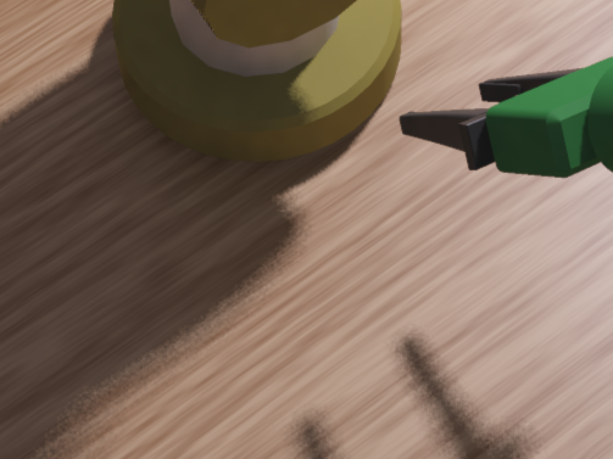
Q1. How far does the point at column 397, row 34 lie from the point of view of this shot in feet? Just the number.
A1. 4.3

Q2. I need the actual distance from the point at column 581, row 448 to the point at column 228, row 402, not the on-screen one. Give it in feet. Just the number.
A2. 0.5

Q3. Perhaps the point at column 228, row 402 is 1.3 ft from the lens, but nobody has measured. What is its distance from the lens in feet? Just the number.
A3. 4.1

